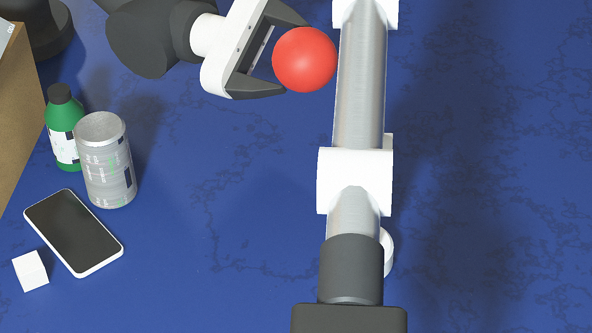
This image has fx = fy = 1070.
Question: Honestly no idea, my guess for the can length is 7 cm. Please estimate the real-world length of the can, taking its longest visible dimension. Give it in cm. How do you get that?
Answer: Distance from the camera ≈ 138.9 cm
Edge pixels: (95, 111), (115, 208)
Span in pixels = √((115 - 95)² + (208 - 111)²) = 99 px
Actual span = distance from the camera × span in pixels / focal length = 138.9 × 99 / 1070 = 12.9 cm
